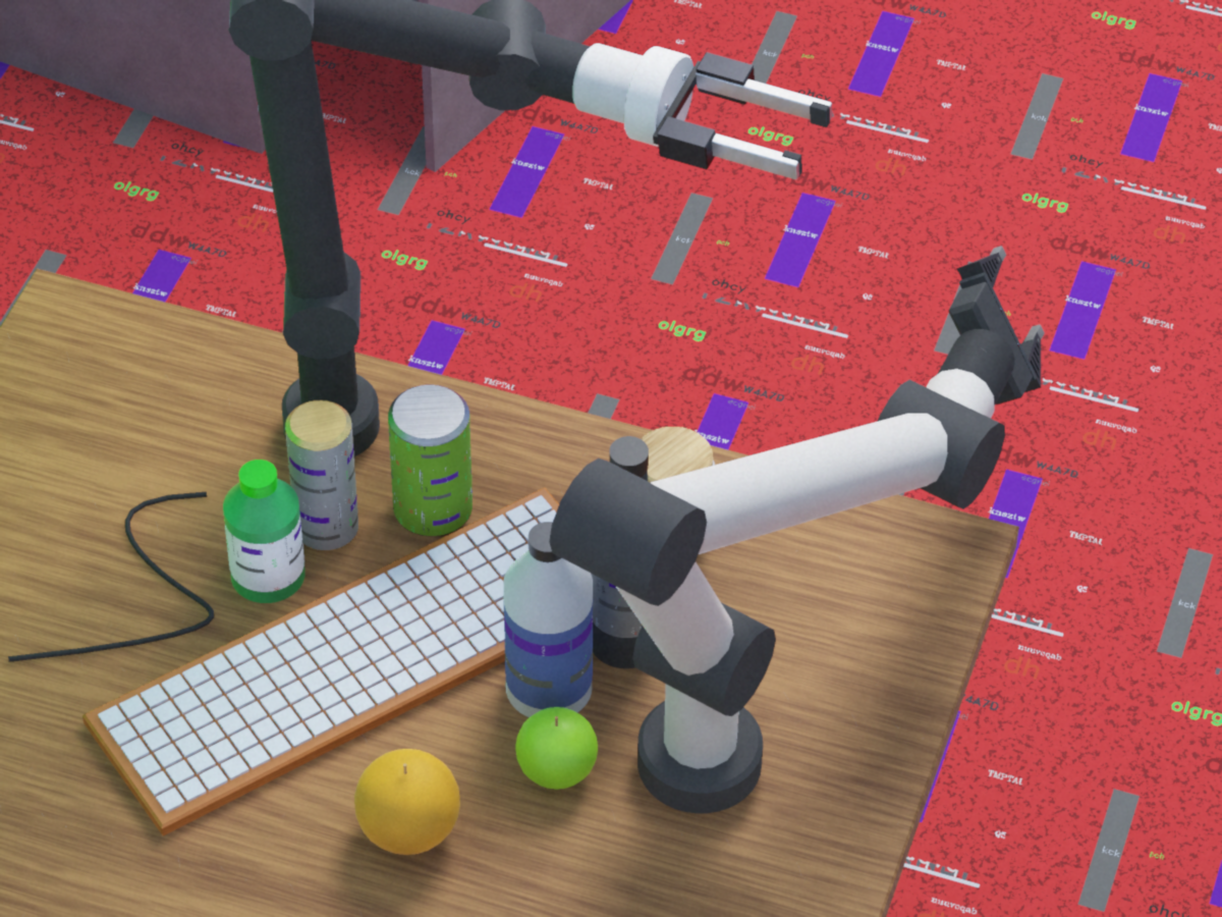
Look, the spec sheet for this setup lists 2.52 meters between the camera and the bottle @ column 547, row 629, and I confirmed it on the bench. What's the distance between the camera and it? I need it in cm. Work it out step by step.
Depth = 252.0 cm (as stated)
No estimate is needed, so the answer is 252.0 cm.
